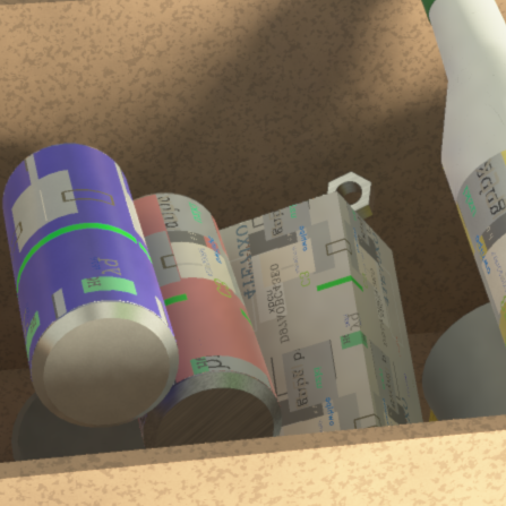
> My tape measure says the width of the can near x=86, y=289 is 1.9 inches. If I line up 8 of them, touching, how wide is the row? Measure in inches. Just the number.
15.2
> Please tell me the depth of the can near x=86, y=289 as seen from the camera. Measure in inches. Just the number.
23.1
